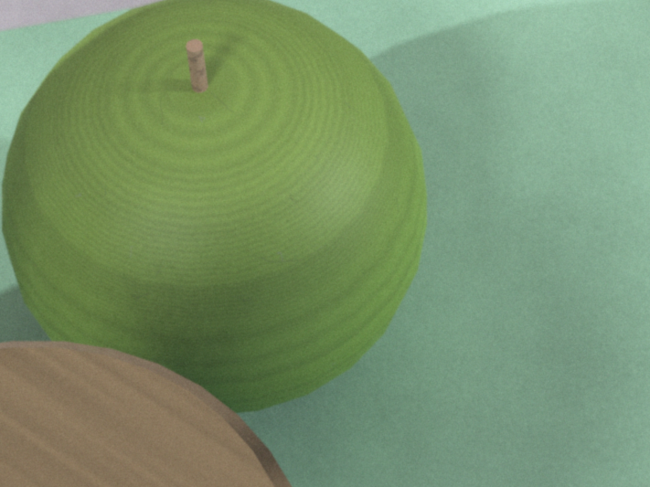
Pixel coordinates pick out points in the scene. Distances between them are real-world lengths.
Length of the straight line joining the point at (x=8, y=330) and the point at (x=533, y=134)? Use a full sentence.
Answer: Going straight from the point at (x=8, y=330) to the point at (x=533, y=134) covers 4.1 inches.
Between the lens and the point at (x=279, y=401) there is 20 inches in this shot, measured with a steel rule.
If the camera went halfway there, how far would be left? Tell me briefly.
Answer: That comes to 10 inches.
